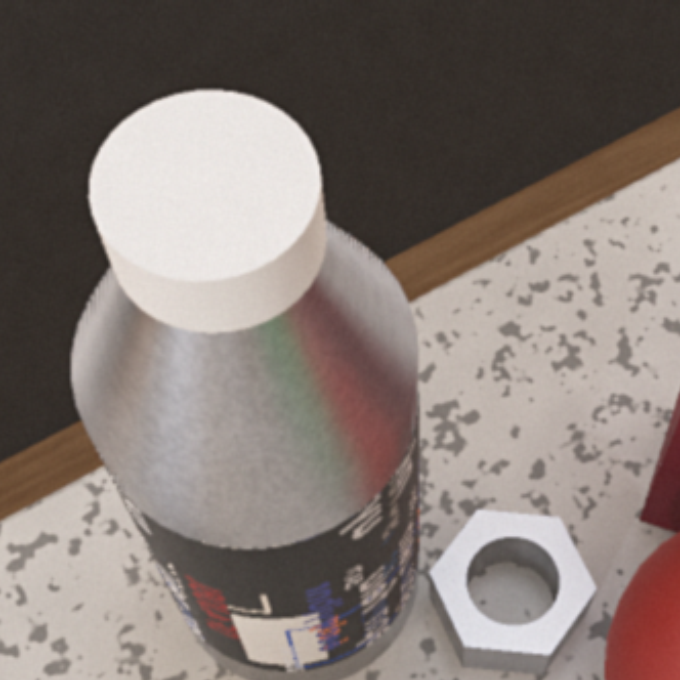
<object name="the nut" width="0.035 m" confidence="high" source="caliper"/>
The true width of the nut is 0.035 m.
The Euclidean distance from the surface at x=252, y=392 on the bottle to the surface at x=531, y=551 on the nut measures 0.126 m.
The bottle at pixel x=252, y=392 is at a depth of 0.194 m.
